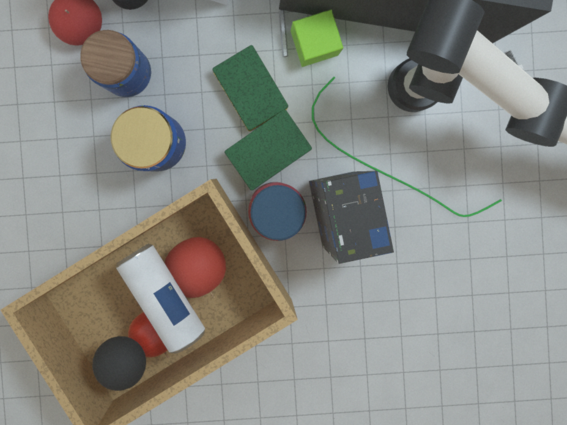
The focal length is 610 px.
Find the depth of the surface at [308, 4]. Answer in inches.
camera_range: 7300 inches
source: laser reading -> That 7300 inches doesn't fit this picture. I'd estimate 31.2 inches.
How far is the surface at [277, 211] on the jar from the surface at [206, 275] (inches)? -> Estimated: 4.9 inches.
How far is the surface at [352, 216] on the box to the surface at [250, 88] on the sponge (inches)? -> It comes to 9.6 inches.
